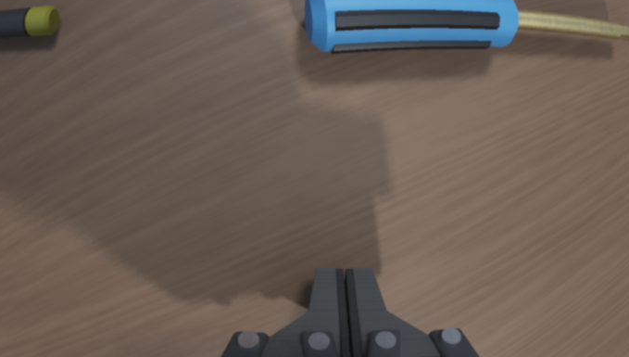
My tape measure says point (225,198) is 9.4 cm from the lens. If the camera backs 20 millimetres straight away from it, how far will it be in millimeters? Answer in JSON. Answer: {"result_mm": 114}
